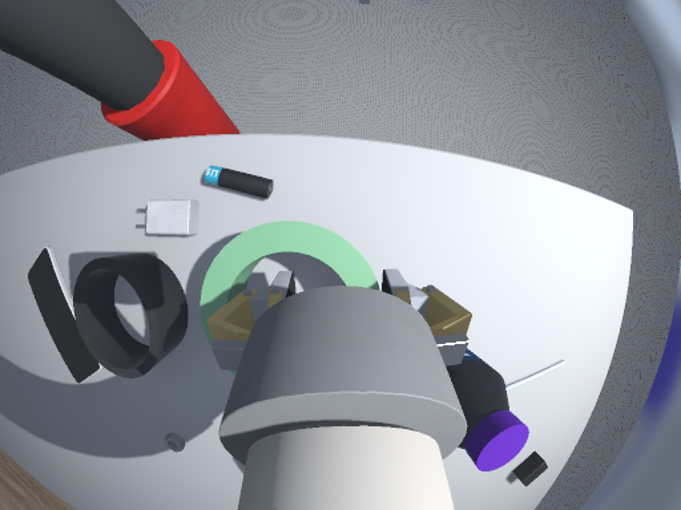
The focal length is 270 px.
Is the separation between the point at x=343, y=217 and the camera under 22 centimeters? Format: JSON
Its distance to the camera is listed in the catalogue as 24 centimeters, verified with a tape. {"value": false}
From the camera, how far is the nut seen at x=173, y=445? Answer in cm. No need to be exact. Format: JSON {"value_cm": 24}
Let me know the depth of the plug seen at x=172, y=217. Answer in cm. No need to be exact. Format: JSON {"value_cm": 21}
